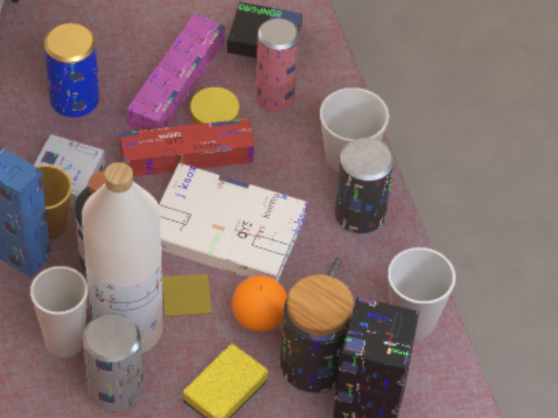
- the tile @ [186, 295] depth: 2.21 m
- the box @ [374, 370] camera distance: 1.97 m
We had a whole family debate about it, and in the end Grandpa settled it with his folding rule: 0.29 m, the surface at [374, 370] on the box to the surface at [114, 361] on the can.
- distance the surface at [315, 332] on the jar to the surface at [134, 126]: 0.47 m
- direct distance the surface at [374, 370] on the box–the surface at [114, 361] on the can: 0.29 m
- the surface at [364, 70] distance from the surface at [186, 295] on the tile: 1.1 m
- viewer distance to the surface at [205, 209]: 2.23 m
